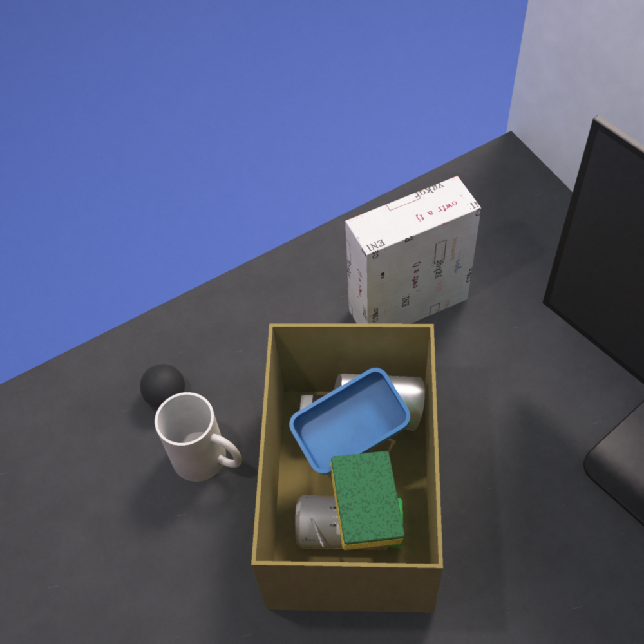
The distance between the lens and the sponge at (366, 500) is 104.5 cm.
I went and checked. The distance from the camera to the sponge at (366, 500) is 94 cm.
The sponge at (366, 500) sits 94 cm from the camera.
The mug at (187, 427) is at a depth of 109.8 cm.
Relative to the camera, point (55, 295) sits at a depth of 209.2 cm.
